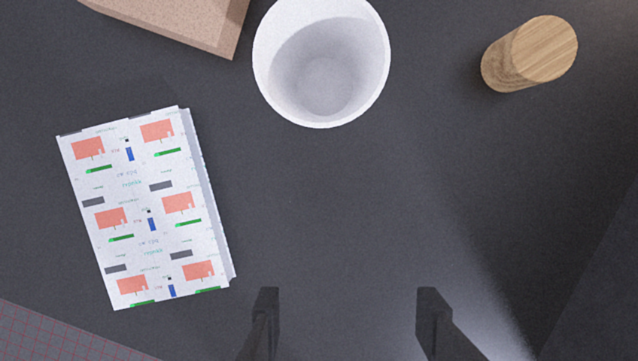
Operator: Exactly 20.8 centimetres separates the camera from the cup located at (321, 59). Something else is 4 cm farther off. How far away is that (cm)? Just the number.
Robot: 24.8
